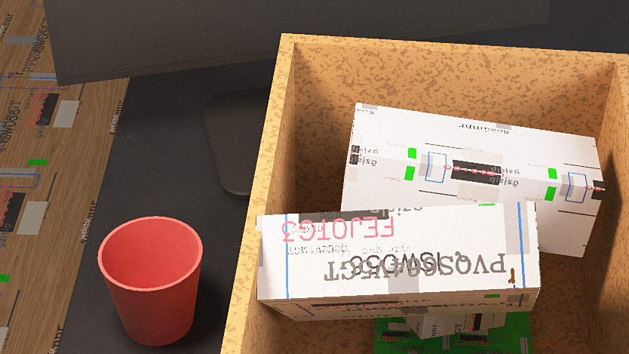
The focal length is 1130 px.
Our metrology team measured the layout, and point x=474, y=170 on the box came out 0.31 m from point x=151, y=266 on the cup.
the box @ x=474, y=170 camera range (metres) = 0.86
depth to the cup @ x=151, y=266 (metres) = 1
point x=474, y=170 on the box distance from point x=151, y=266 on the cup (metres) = 0.31
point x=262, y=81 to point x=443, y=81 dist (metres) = 0.34
